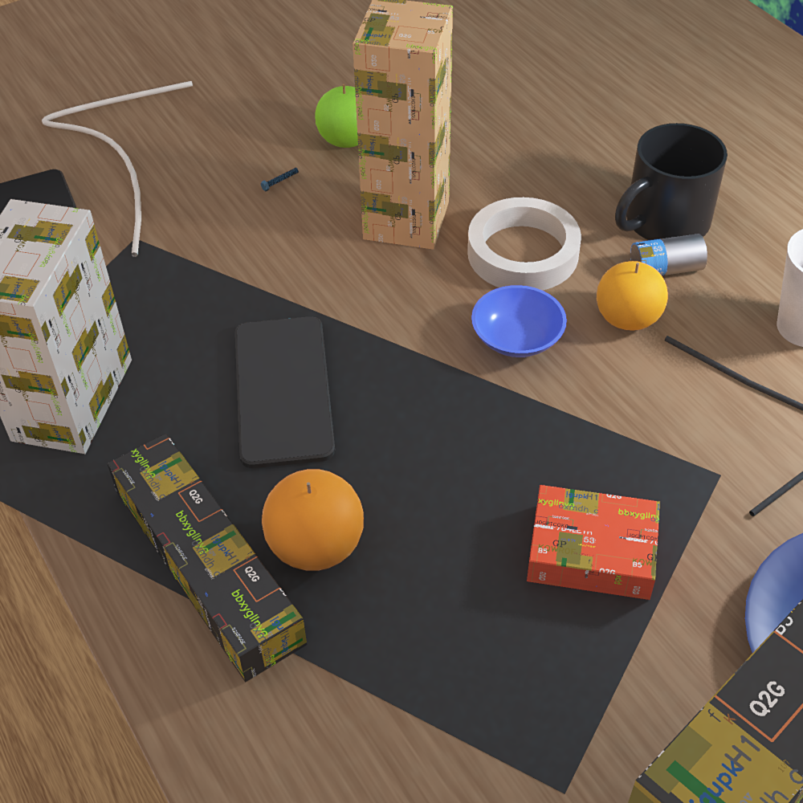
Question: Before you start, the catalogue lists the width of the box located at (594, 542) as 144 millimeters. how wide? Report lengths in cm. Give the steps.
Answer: Actual span ~ 14.4 cm (given)
No estimate is needed, so the answer is 14.4 cm.
